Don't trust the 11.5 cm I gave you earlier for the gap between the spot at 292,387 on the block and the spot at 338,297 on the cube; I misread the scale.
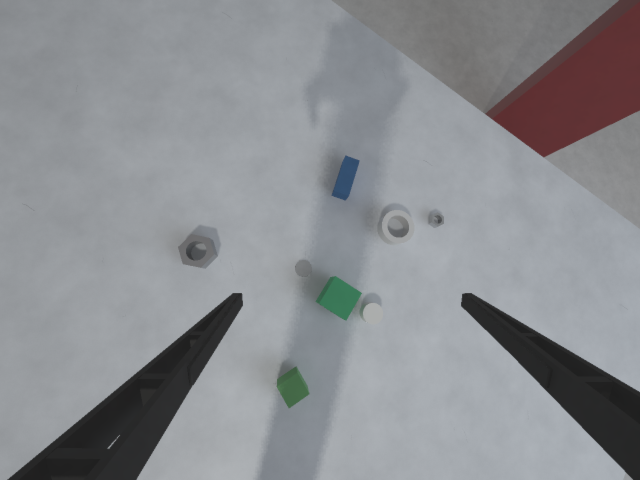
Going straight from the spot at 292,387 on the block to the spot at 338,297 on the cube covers 11.8 cm.
